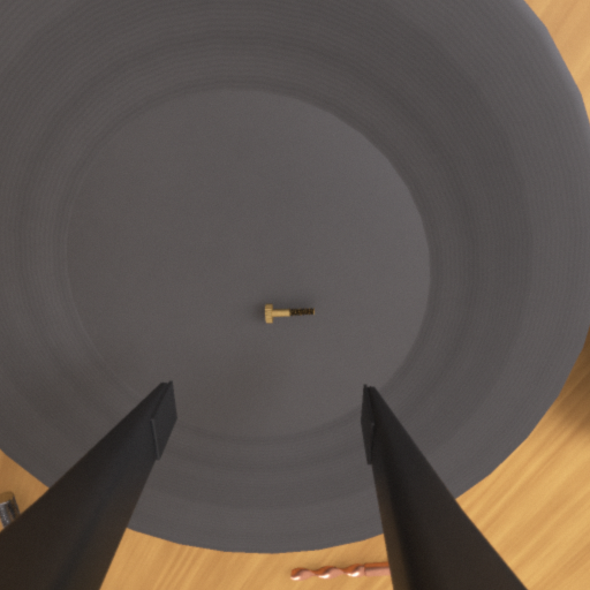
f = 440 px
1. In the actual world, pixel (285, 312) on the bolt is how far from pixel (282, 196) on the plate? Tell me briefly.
My estimate is 4.1 cm.
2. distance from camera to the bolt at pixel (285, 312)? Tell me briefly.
About 16.2 cm.
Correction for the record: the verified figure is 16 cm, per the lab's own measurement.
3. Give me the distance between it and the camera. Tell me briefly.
That's 16 cm.
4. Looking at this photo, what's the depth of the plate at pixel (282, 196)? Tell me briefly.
15 cm from the camera.
